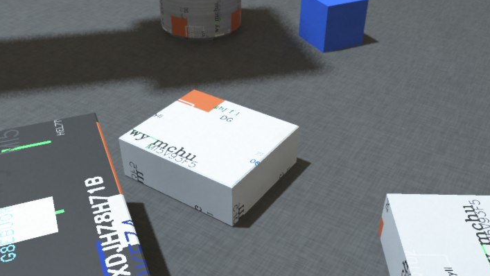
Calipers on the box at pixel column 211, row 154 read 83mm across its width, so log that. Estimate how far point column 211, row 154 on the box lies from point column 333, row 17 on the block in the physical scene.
It comes to 209mm.
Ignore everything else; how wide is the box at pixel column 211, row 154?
83mm
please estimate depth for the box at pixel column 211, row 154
The depth is 277mm.
